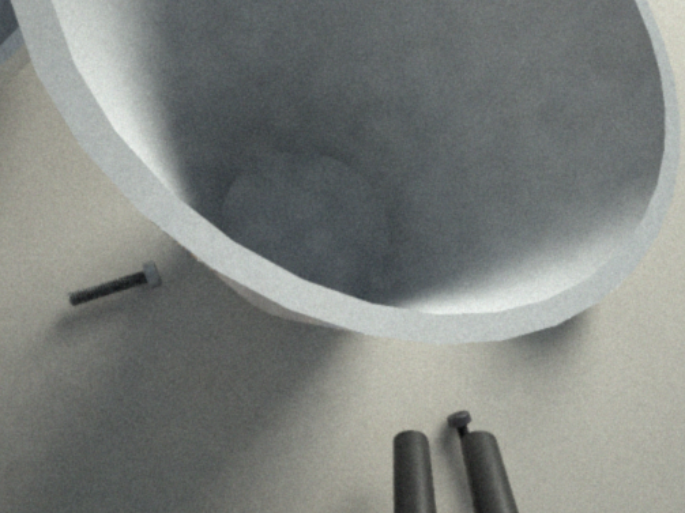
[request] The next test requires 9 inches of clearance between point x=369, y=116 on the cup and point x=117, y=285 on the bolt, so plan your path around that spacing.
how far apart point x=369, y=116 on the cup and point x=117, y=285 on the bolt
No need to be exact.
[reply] 3 inches.
